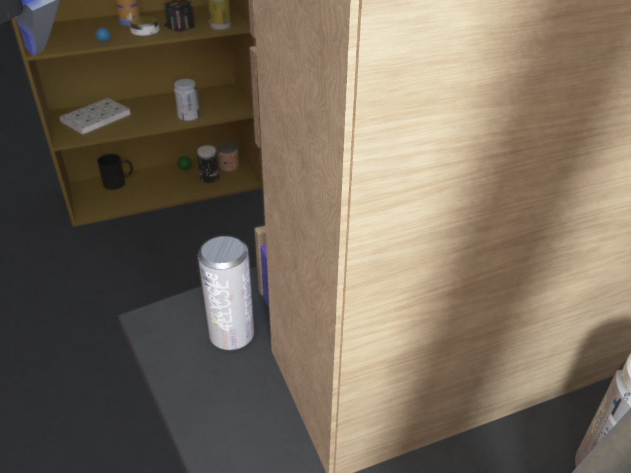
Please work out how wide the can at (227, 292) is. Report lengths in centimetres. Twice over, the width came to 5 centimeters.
According to the information above, 5 cm.

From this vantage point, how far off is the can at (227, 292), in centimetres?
It's 64.5 cm away.

